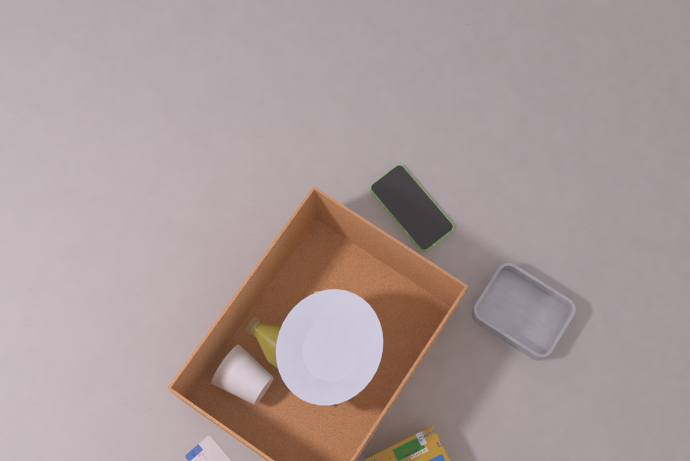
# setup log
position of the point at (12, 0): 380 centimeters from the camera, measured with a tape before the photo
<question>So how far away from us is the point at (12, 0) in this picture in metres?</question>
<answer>Based on your figure, 3.8 m.</answer>
